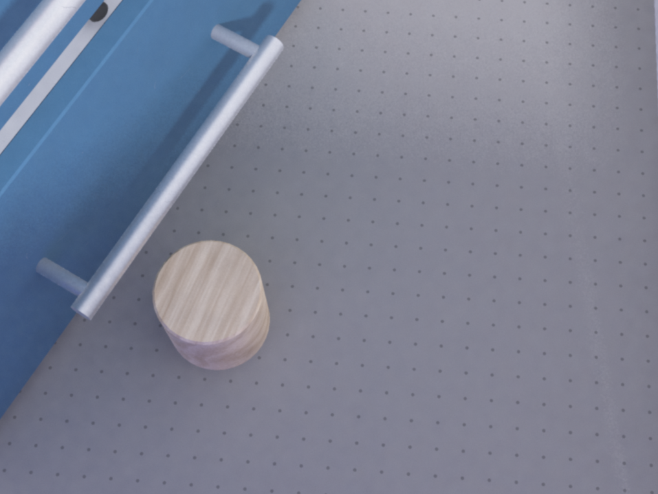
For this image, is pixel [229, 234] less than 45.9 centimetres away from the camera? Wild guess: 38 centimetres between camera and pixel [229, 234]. no
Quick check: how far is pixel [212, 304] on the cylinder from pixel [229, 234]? A straight line from pixel [212, 304] on the cylinder to pixel [229, 234] would be 7.8 centimetres long.
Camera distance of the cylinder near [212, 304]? The camera is separated from the cylinder near [212, 304] by 51 centimetres.
